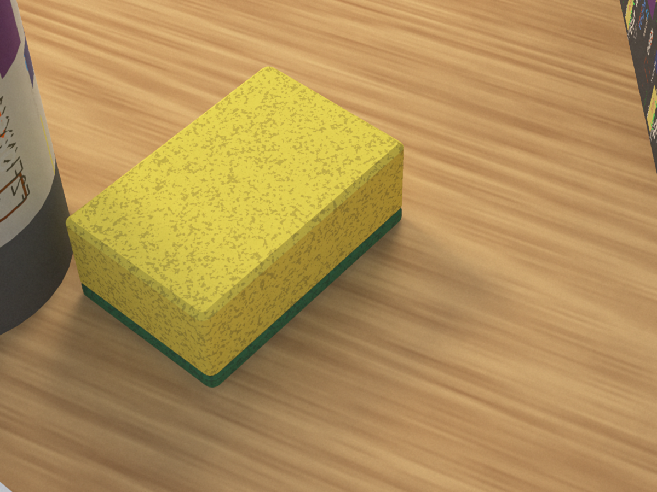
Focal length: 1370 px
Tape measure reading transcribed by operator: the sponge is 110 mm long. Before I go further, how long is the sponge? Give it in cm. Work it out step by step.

Real span = 11.0 cm (from the question)
So the length is 11.0 cm.
